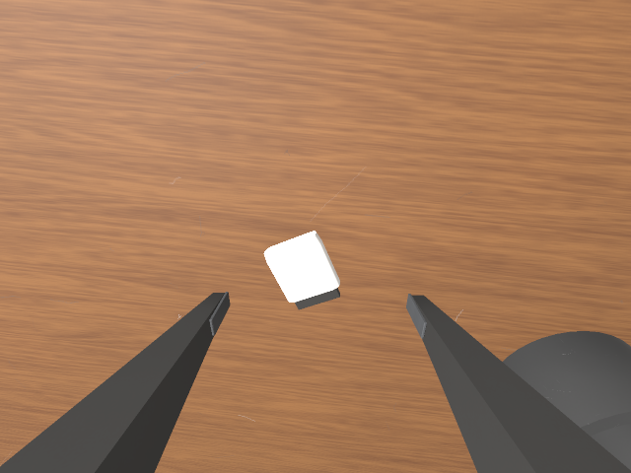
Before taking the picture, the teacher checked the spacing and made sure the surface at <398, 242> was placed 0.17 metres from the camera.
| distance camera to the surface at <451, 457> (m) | 0.257 |
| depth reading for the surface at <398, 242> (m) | 0.17 |
